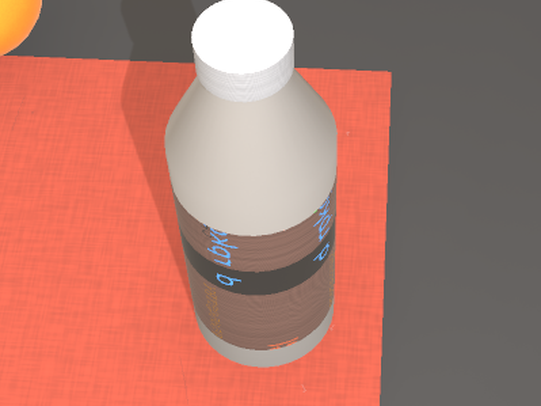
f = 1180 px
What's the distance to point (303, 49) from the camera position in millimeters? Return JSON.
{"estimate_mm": 561}
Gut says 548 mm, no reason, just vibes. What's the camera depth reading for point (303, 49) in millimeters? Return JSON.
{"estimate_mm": 561}
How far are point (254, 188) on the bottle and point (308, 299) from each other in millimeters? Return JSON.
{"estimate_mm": 79}
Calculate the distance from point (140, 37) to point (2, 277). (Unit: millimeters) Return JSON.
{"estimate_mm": 142}
